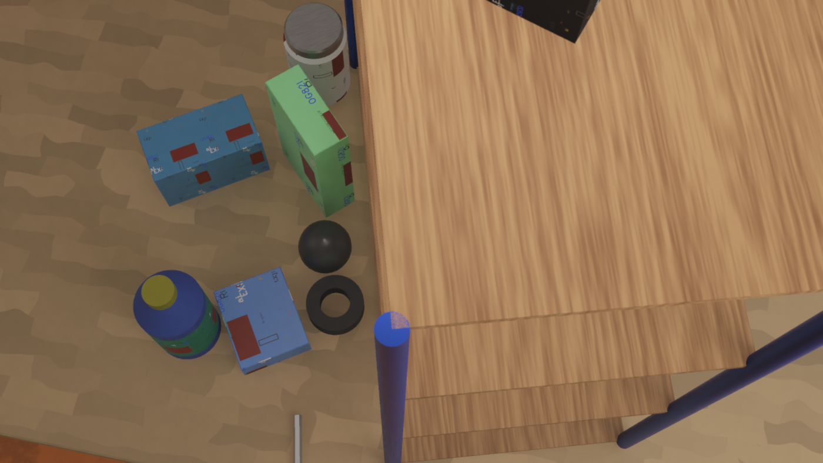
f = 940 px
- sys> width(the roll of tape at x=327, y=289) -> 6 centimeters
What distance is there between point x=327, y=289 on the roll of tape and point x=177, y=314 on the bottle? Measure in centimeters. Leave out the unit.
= 17
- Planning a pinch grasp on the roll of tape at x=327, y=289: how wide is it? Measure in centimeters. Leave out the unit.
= 6
